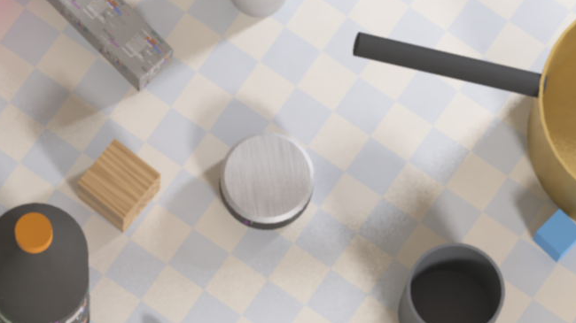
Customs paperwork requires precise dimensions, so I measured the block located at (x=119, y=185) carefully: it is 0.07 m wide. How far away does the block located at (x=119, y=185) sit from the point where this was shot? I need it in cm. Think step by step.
True size = 7.0 cm, as given
Opposite edges: (92, 164), (144, 205)
Apparent size = √((144 - 92)² + (205 - 164)²) = 66 px
Focal length ≈ 3440 px
Distance = focal length · true size / apparent size = 3440 · 7.0 / 66 = 364.8 cm
